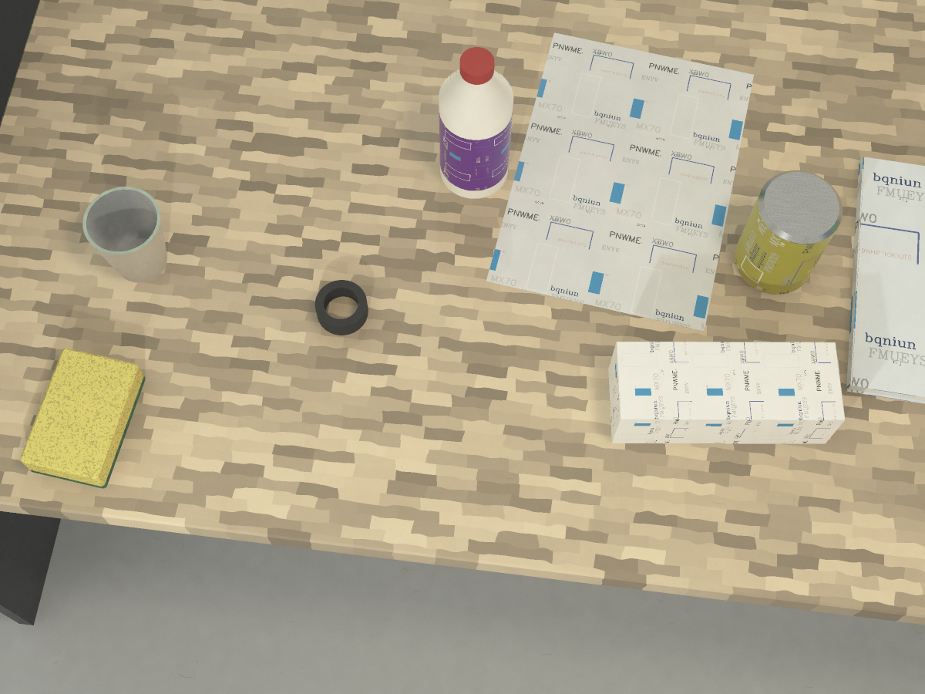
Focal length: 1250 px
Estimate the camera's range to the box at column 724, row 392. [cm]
107.9 cm
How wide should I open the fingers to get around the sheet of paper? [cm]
21 cm
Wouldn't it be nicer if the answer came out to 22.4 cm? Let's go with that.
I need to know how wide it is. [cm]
21 cm
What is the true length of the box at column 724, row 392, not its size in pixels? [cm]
19.8 cm
